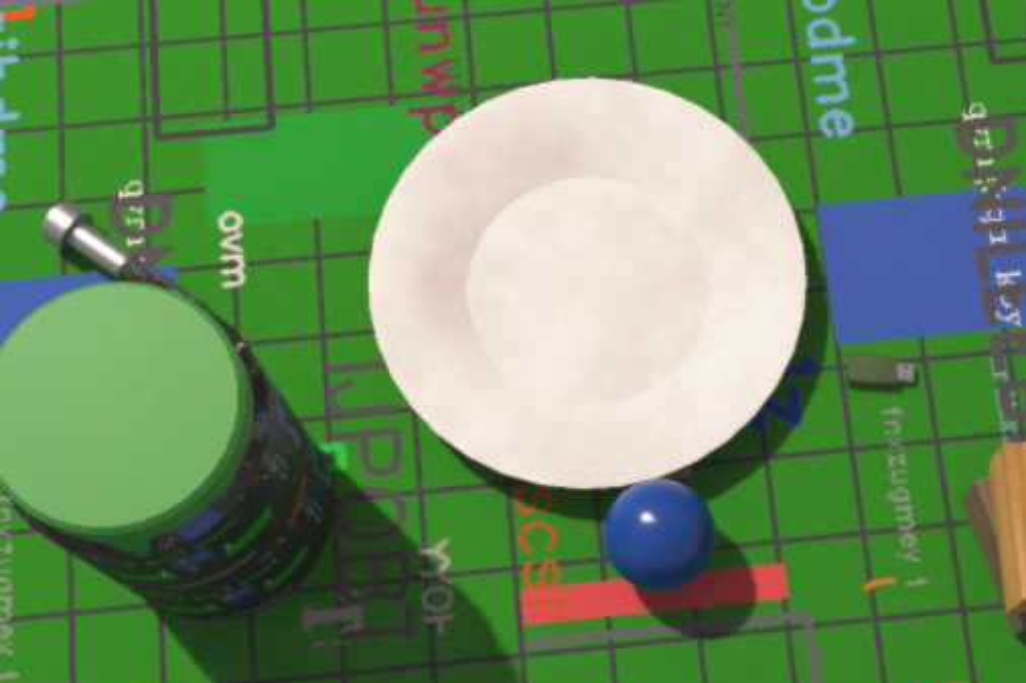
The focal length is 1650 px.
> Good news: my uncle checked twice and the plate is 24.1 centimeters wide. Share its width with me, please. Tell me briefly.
The span of the plate from edge to edge is 24.1 centimeters.
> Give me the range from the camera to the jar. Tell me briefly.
The distance between the lens and the jar is 70.8 centimeters.
